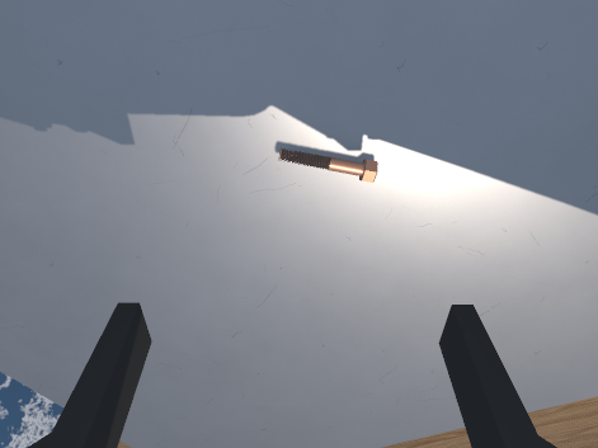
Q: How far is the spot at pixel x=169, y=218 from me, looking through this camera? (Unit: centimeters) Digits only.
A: 21.3
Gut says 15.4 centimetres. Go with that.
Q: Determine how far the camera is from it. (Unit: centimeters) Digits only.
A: 21.3
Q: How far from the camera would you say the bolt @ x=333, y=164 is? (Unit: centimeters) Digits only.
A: 18.3
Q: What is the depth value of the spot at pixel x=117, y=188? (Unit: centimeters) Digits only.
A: 20.3
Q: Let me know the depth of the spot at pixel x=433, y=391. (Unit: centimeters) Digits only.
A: 29.9
